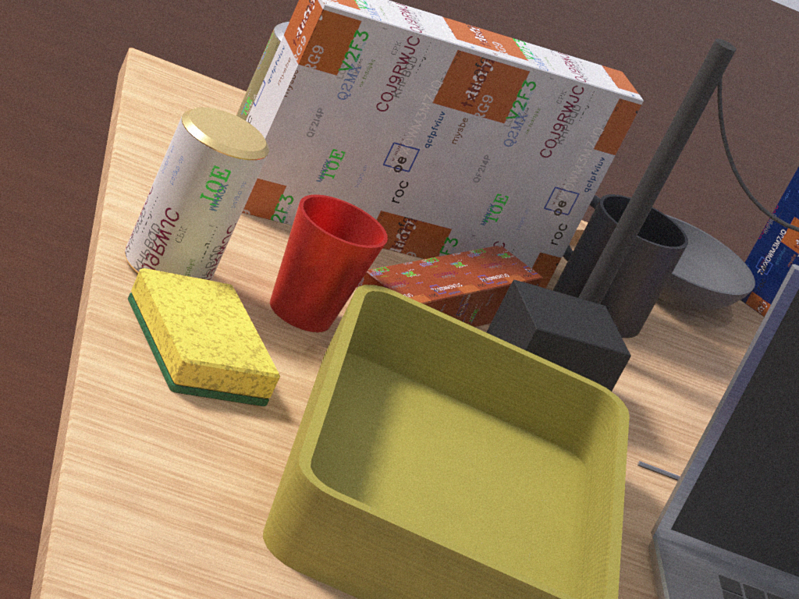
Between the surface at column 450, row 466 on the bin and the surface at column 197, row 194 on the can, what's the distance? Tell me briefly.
Looks like 0.26 m.
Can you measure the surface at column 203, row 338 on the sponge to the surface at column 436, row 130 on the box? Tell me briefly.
Estimated: 0.35 m.
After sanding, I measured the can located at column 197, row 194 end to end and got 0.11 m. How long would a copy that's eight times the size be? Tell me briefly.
It works out to 0.88 m.
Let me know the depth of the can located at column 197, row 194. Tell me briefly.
1.48 m from the camera.
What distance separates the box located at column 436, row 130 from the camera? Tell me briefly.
Depth: 1.67 m.
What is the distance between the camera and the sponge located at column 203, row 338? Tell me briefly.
1.43 m.
